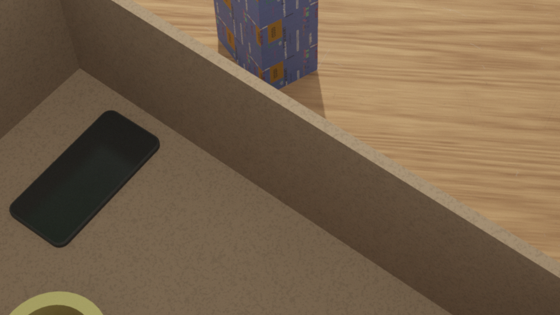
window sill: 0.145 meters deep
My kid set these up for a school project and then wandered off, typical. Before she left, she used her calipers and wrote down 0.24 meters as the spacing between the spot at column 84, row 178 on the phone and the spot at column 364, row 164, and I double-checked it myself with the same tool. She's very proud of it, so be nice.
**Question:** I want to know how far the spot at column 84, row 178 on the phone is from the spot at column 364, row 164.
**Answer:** 0.24 meters

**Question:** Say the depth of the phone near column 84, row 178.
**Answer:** approx. 0.78 meters

